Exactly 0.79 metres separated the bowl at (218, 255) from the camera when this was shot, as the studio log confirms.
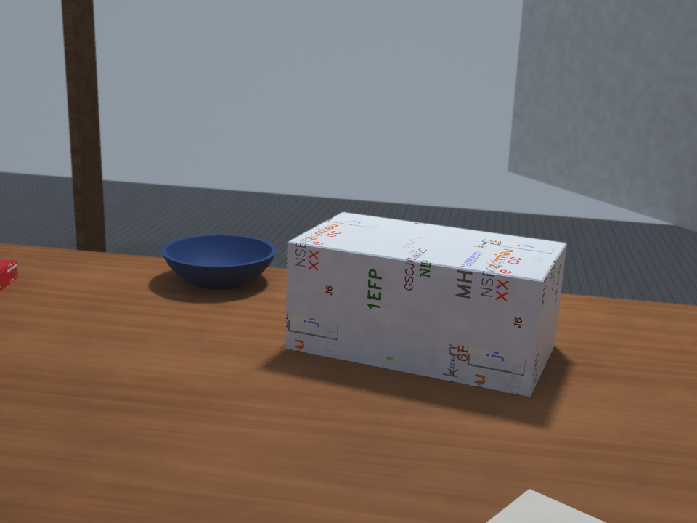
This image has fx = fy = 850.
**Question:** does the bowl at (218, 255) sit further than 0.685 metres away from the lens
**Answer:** yes

